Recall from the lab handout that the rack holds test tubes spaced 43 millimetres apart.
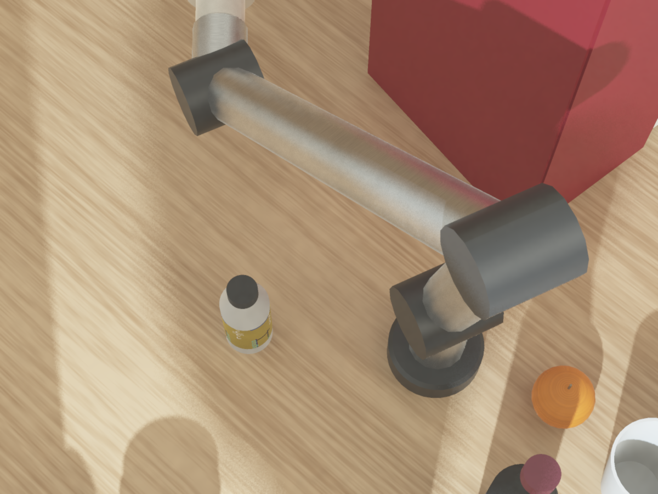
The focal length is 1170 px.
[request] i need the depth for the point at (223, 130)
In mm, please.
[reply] 1312 millimetres
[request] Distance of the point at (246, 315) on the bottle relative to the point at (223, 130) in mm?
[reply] 277 millimetres
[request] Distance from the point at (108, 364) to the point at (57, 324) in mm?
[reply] 72 millimetres
